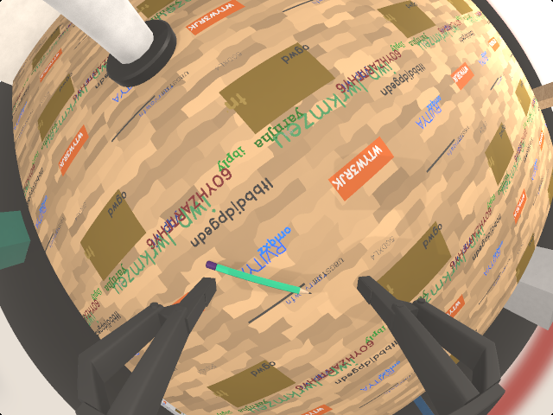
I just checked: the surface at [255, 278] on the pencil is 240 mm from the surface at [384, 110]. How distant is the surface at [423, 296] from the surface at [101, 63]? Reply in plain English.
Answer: It comes to 587 mm.
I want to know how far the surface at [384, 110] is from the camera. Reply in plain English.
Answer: Depth: 213 mm.
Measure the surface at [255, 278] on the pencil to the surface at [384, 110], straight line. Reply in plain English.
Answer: Straight line: 240 mm.
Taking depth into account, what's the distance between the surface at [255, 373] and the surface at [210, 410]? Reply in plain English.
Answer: 144 mm
